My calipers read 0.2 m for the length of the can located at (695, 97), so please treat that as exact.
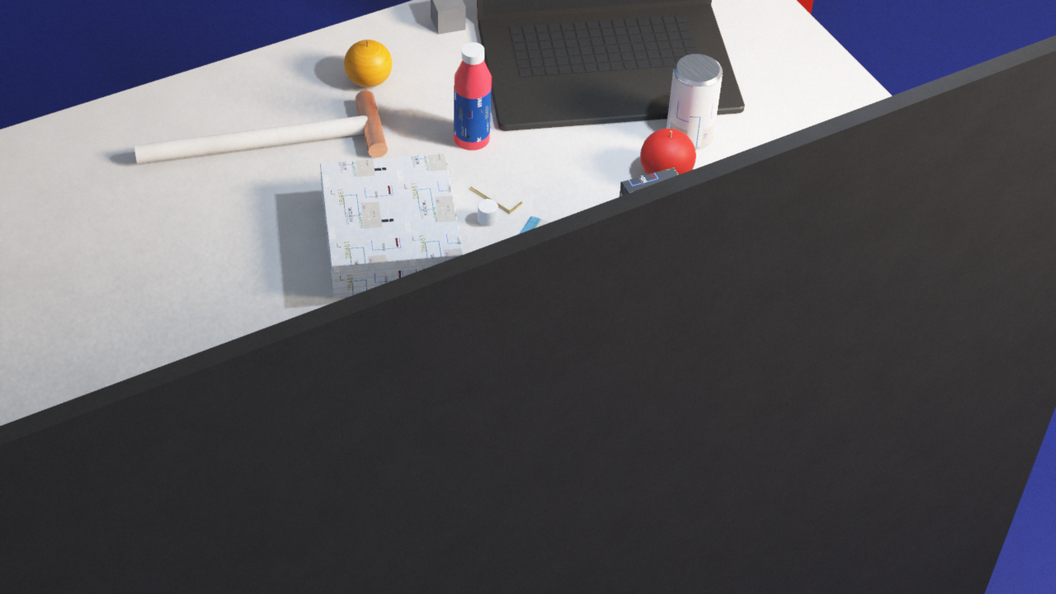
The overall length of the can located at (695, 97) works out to 0.2 m.
